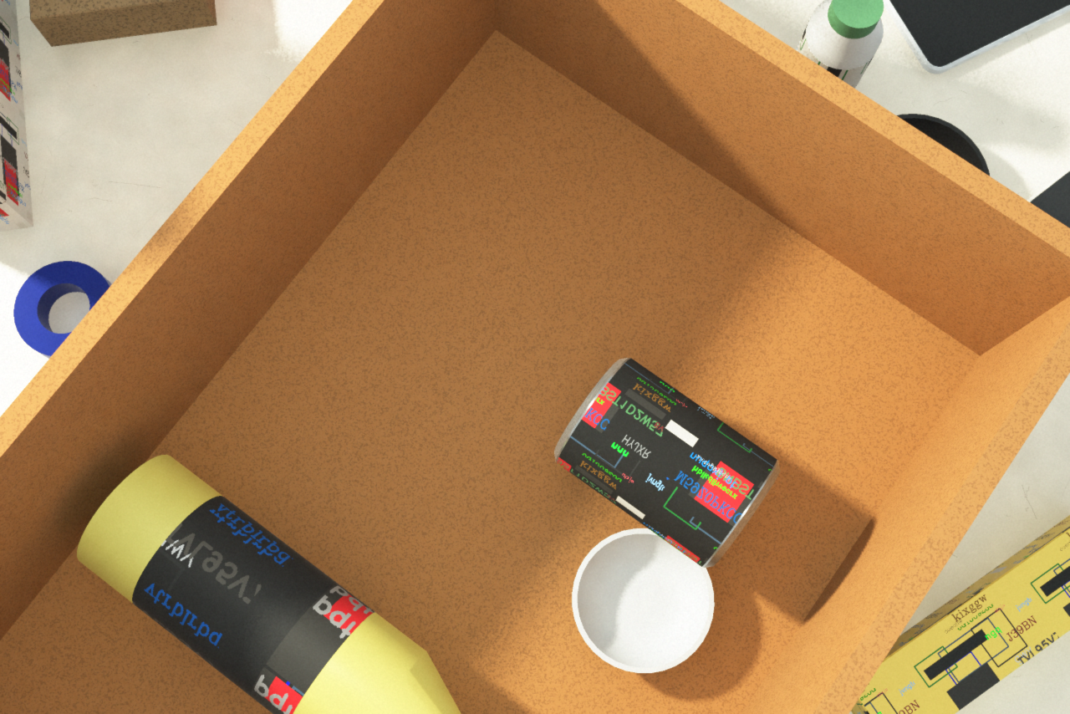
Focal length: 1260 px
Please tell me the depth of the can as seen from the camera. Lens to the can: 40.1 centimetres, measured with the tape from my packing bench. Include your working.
Distance = 40.1 cm, as given
There's nothing to calculate: the depth is 40.1 cm.
